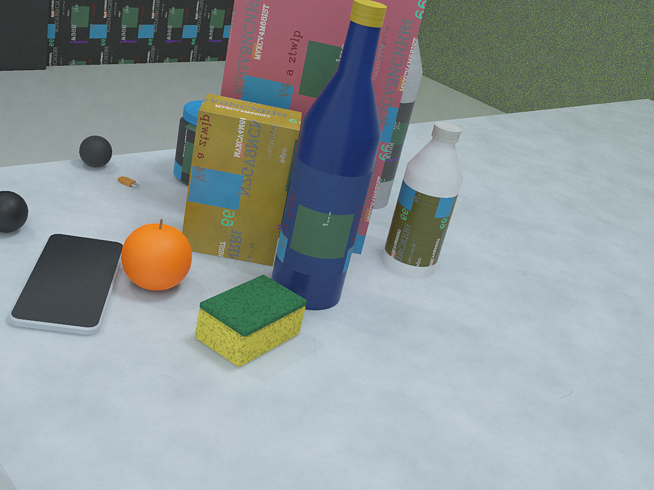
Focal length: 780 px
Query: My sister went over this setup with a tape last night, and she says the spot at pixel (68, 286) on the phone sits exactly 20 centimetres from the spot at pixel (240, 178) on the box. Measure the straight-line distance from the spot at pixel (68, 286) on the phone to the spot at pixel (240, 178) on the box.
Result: 20 centimetres
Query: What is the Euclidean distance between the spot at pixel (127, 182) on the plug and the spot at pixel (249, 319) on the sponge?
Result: 34.8 centimetres
